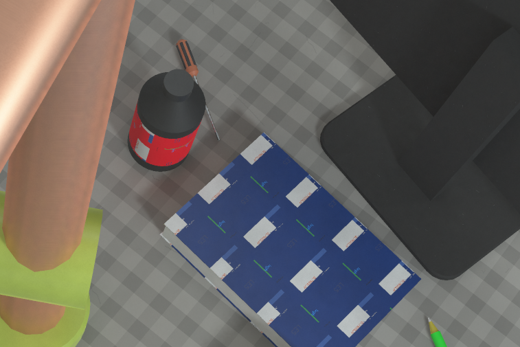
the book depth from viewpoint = 1.32 m
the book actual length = 0.23 m
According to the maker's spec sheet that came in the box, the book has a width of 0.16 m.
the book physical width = 0.16 m
